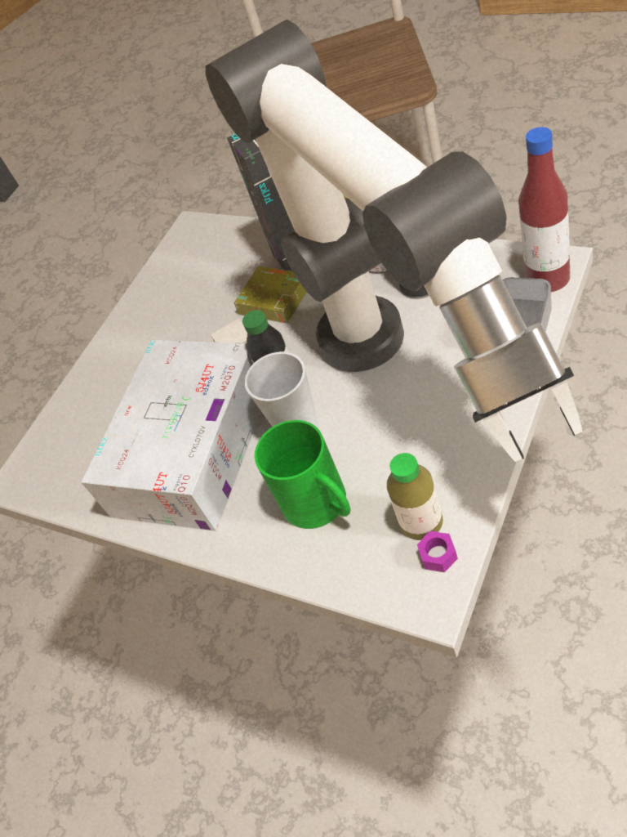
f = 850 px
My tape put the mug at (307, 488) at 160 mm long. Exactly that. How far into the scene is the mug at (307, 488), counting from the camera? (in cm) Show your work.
True size = 16.0 cm (given)
Opposite edges: (278, 424), (321, 526)
Size in the image = √((321 − 278)² + (526 − 424)²) = 111 px
Distance = focal length × true size ÷ size in the image = 850 × 16.0 ÷ 111 = 122.5 cm
